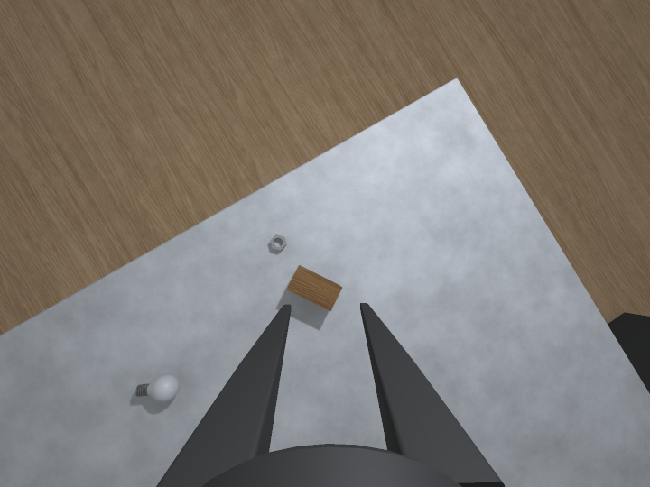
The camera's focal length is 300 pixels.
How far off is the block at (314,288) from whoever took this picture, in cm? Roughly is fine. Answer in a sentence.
I'd say 37 cm.
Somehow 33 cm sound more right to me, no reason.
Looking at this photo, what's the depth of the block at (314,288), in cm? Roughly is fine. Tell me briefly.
Close to 37 cm.
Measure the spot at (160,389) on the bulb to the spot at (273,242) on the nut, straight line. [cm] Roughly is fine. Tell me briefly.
Around 22 cm.
